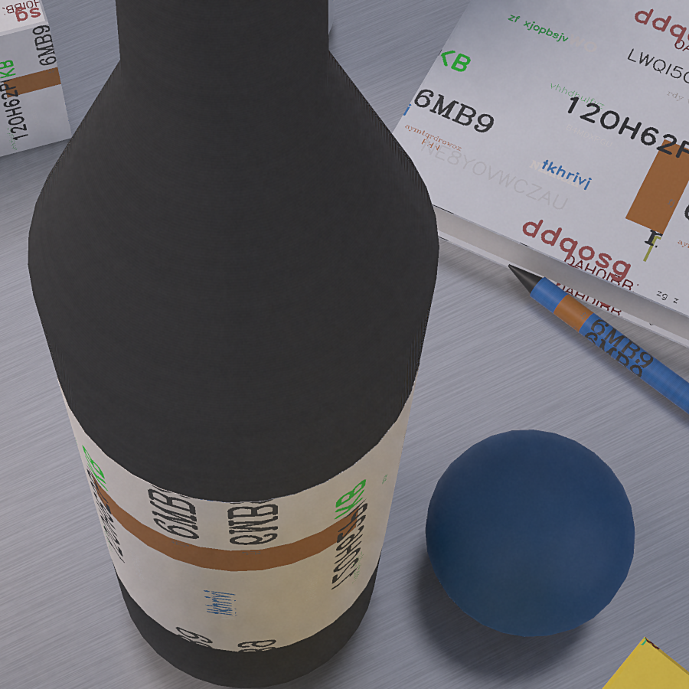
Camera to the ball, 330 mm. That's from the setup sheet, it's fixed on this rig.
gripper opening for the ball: 47 mm.
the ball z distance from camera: 330 mm.
